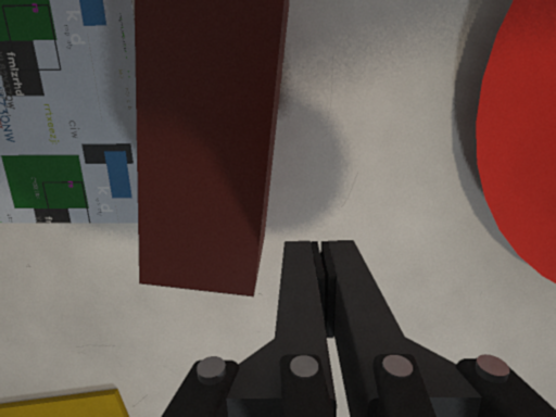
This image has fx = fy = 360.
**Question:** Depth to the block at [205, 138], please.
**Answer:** around 10.1 cm

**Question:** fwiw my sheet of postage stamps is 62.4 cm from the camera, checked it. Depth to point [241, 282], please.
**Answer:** around 11.5 cm

